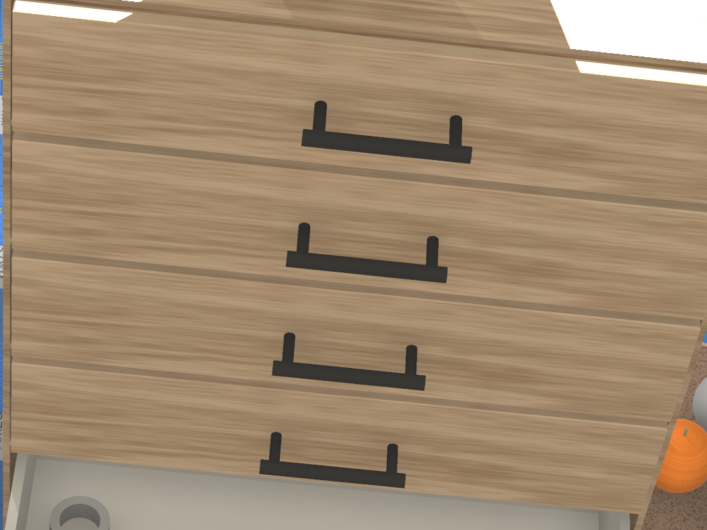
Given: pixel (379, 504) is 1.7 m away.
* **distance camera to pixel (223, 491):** 1.69 m
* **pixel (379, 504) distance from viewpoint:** 1.7 m
